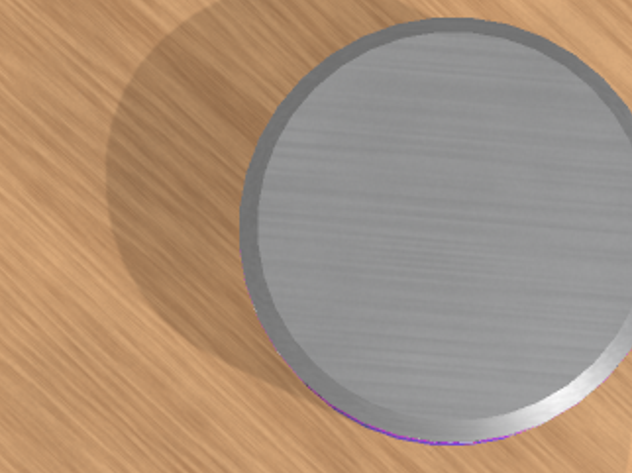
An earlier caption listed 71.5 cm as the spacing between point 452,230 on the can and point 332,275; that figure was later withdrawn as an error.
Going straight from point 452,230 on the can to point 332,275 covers 2.5 cm.
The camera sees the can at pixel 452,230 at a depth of 36.5 cm.
